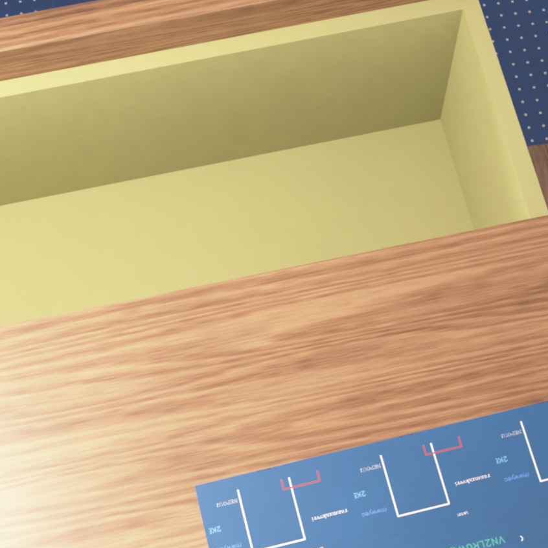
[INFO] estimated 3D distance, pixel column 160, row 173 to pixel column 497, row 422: 27.5 cm
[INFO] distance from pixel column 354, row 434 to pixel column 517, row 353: 6.9 cm
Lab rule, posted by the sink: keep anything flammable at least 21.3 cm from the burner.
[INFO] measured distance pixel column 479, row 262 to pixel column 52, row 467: 17.8 cm
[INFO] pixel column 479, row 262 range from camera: 54.3 cm
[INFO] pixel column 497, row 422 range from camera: 49.4 cm
